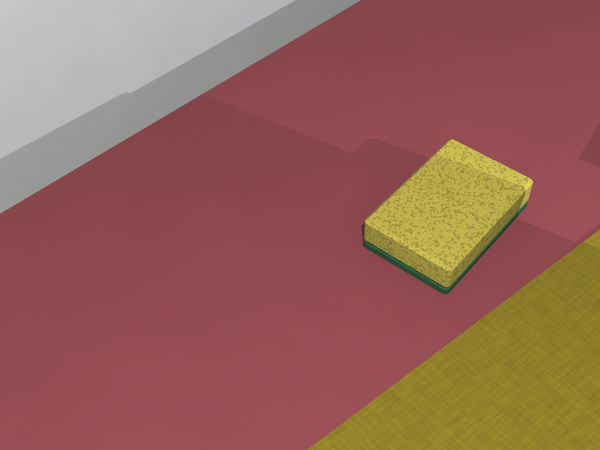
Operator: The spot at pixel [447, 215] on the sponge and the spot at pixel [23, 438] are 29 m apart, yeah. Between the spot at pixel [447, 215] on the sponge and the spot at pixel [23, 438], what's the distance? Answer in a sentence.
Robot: That 29 m doesn't fit this picture. I'd estimate 29 centimeters.
